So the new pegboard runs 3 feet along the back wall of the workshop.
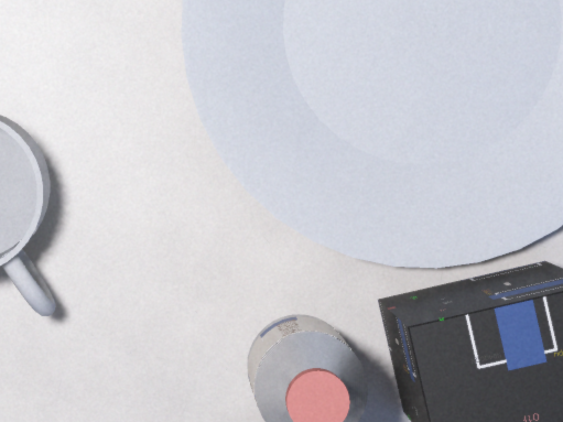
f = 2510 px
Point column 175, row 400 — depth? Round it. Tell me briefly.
The depth is 4 feet.
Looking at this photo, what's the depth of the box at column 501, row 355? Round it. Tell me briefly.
It's roughly 4 feet from the lens.
